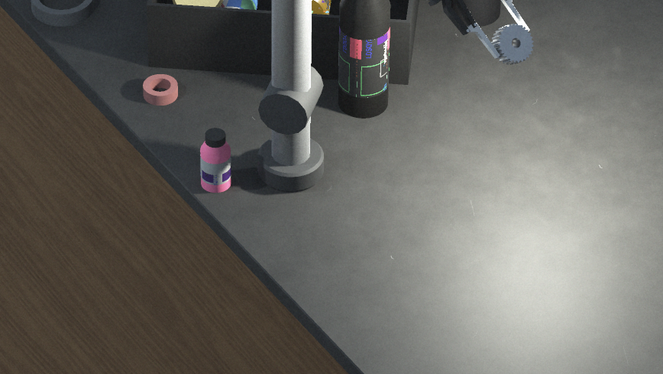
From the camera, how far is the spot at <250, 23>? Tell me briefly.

Around 5.38 meters.

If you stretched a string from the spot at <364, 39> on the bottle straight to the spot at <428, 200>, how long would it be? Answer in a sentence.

That's roughly 0.26 meters.

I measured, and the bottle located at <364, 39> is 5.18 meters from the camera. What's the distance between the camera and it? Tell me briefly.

5.18 meters.

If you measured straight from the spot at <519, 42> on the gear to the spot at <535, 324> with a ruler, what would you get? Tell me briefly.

Straight line: 0.39 meters.

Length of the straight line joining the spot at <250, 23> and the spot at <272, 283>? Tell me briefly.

Straight line: 0.47 meters.

